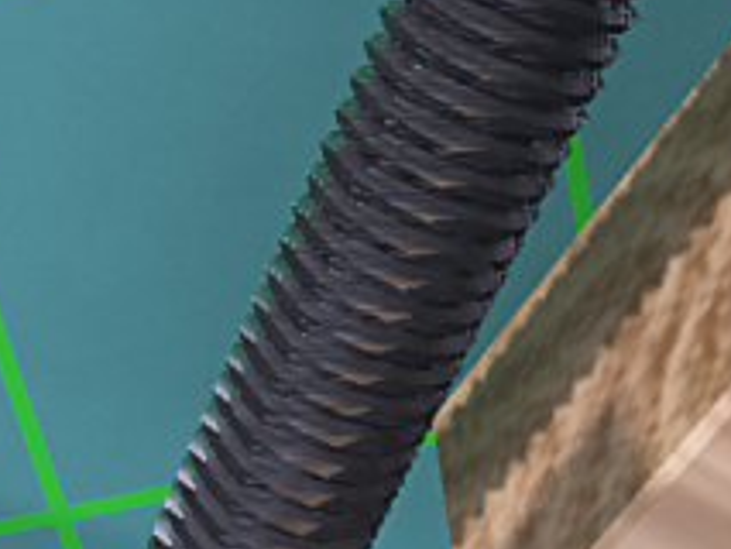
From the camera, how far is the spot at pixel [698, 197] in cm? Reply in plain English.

Approximately 12.2cm.

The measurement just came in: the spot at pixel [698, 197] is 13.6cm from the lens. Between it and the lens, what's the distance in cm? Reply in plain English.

The stated value is 13.6cm.

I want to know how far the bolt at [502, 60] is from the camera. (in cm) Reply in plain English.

12.2cm.

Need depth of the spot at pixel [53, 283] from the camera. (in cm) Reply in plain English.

Depth: 15.4cm.

